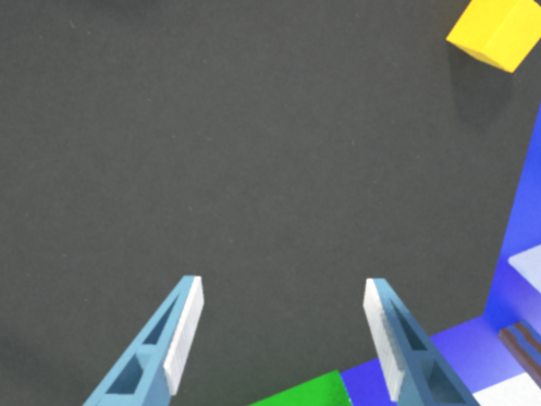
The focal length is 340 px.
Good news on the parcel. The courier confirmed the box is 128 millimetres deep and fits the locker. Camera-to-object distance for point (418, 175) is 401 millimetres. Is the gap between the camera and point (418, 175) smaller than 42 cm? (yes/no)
Yes.

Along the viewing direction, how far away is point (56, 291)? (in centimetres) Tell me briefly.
Depth: 37.1 cm.

